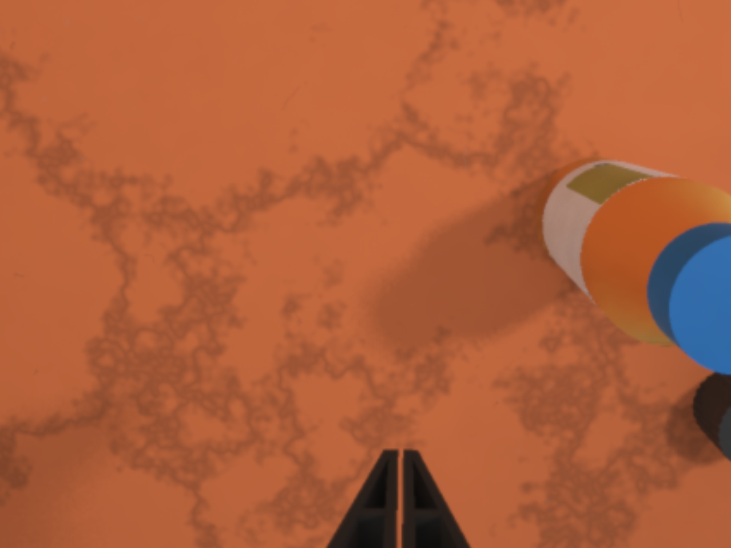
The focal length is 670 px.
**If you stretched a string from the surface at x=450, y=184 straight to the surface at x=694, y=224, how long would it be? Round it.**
approx. 0.11 m

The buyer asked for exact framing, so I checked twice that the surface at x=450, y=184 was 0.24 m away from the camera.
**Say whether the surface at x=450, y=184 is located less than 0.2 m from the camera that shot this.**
nope

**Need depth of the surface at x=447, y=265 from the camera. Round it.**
approx. 0.25 m

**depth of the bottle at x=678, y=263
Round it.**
approx. 0.13 m

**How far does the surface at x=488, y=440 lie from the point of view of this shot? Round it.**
approx. 0.26 m

